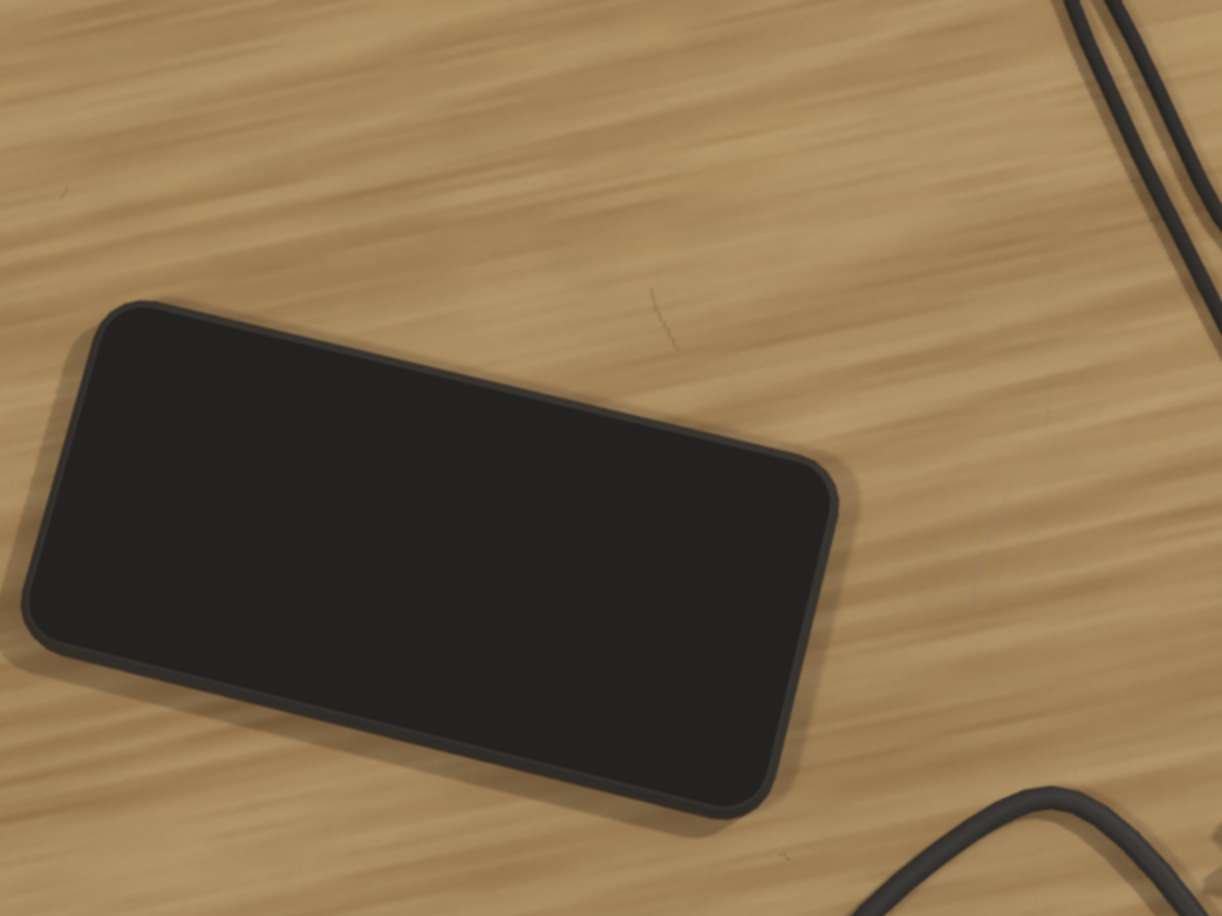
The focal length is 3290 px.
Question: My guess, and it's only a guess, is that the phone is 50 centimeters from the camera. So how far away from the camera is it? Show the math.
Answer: True size ≈ 15.6 cm
Endpoints: (58, 462), (807, 649)
Size in the image = √((807 − 58)² + (649 − 462)²) = 772 px
Depth = focal length × true size / size in the image = 3290 × 15.6 / 772 = 66.5 cm
